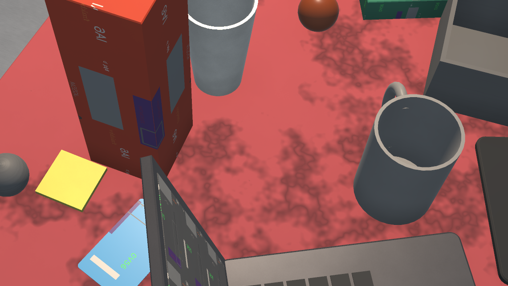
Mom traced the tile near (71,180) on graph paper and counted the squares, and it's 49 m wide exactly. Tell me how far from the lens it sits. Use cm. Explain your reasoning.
49 m can't be right, so I'll go by the picture.
Physical span ≈ 4.9 cm
Edges: (48, 170), (94, 190)
Apparent span = √((94 − 48)² + (190 − 170)²) = 50 px
Focal length ≈ 720 px
Depth = focal length × physical span / apparent span = 720 × 4.9 / 50 = 70.6 cm
